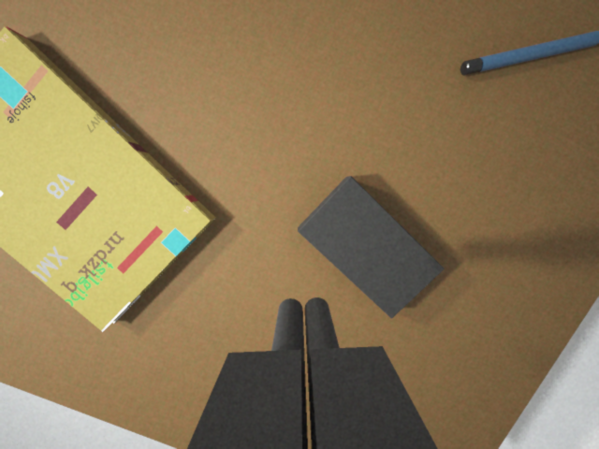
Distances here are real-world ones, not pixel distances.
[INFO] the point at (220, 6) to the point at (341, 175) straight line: 17.6 centimetres
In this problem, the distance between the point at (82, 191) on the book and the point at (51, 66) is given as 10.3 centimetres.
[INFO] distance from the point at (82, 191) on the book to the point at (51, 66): 10.3 centimetres
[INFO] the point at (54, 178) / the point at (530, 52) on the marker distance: 41.7 centimetres
